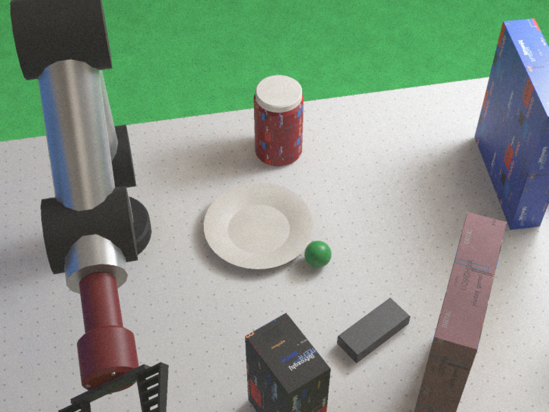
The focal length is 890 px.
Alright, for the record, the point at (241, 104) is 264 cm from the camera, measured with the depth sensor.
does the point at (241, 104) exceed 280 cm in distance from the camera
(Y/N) N.
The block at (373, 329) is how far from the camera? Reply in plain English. The range from the camera to the block at (373, 329) is 117 cm.
